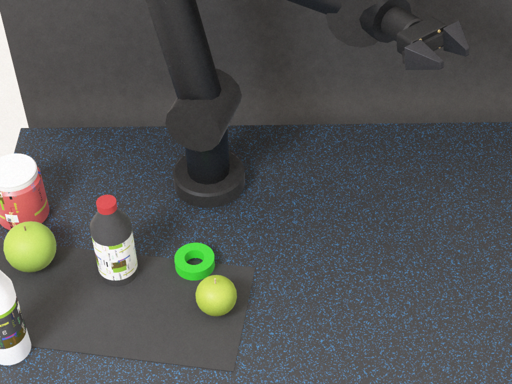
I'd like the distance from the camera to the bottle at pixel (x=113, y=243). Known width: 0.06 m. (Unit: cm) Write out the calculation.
Real size = 6.0 cm (your figure)
Edge pixels: (93, 244), (133, 236)
Size in the image = sqrt((133 - 93)^2 + (244 - 236)^2) = 41 px
Focal length ≈ 930 px
Depth = focal length * real size / size in the image = 930 * 6.0 / 41 = 136.1 cm
